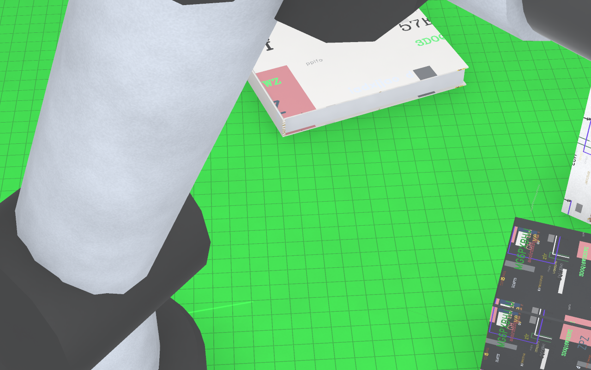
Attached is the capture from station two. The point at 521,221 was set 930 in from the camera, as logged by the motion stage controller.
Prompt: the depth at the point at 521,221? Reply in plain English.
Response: That 930 in doesn't fit this picture. I'd estimate 23.3 in.

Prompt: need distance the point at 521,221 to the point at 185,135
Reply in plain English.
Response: Straight line: 10.4 in.

